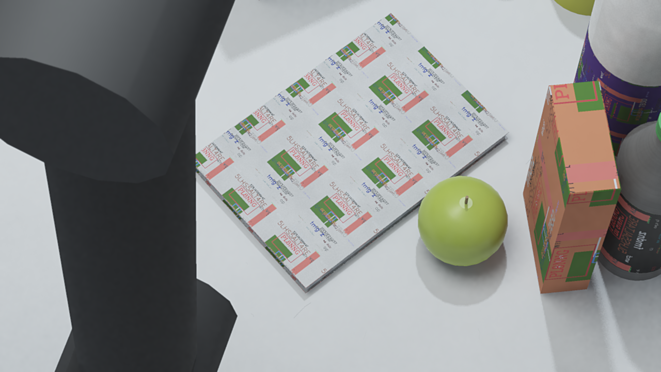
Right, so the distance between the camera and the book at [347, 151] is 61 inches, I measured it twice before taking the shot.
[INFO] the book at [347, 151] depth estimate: 61 inches
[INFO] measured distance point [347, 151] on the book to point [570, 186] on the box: 10 inches
